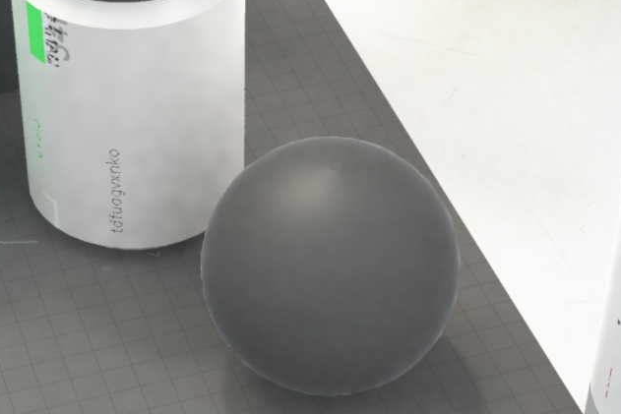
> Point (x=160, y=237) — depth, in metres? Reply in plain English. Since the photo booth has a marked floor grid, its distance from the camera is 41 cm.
0.41 metres, going by the figure you gave.
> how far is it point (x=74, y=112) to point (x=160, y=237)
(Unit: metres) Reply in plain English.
0.037 metres
